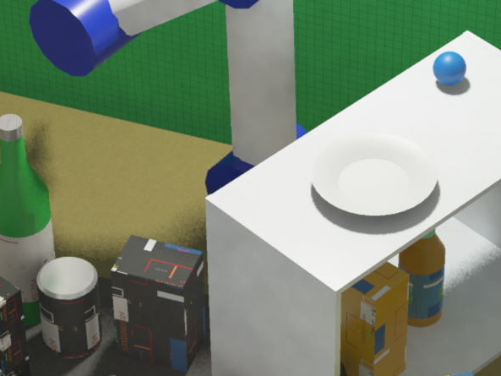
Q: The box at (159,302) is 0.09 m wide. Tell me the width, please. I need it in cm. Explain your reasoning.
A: Real span ≈ 9.0 cm (given)
Answer: 9.0 cm
